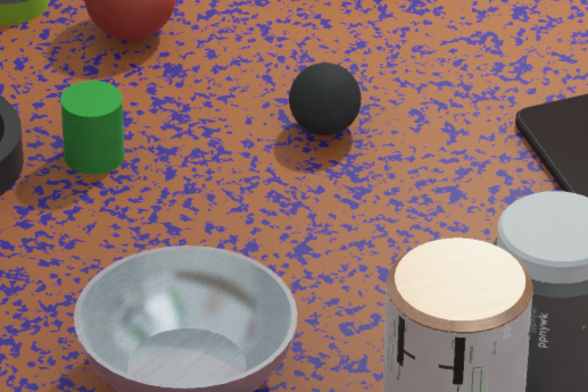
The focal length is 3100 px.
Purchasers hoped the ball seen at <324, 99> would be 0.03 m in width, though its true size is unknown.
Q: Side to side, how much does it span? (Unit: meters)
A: Just about 0.04 m.
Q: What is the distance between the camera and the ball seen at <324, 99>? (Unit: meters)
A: Its depth is about 1.8 m.
